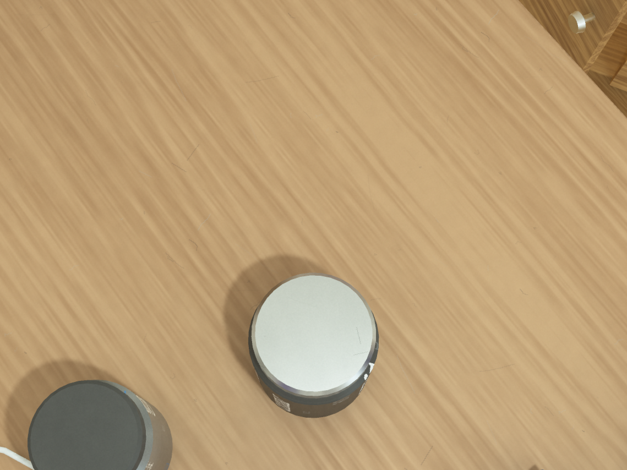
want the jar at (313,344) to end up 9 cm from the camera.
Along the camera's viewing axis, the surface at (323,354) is 48 cm out.
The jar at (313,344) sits 48 cm from the camera.
